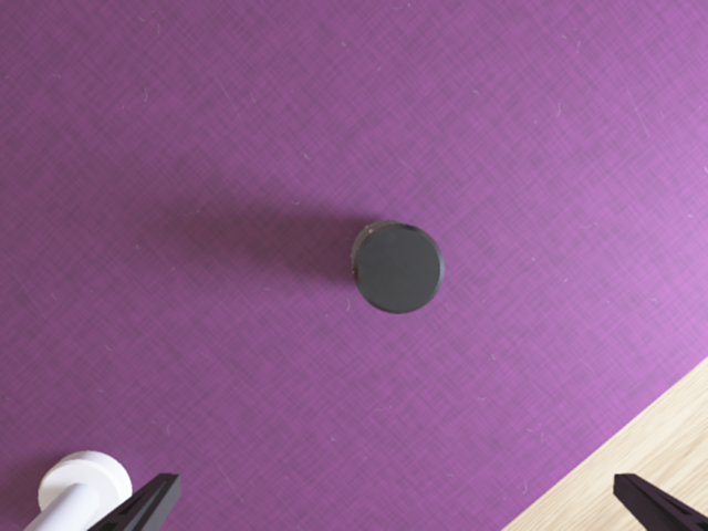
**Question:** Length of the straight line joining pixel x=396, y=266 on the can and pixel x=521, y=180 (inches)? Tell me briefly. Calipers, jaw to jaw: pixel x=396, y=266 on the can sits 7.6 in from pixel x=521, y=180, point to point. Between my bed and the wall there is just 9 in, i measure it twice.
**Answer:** The straight-line distance between pixel x=396, y=266 on the can and pixel x=521, y=180 is 7.6 in.

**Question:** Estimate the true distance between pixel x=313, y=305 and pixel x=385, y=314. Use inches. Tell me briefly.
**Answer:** Measured in 3D, the distance from pixel x=313, y=305 to pixel x=385, y=314 is 3 in.

